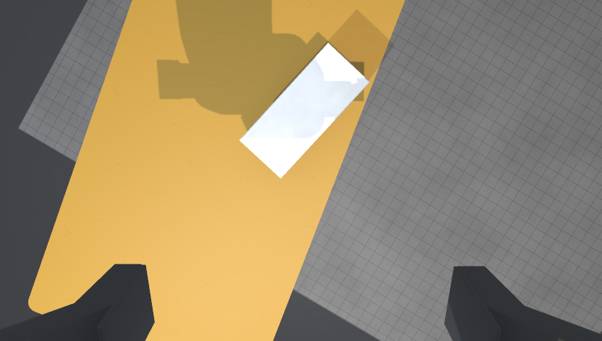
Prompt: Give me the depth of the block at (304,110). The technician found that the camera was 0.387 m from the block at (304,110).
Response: 0.387 m

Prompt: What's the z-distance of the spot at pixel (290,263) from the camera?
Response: About 0.492 m

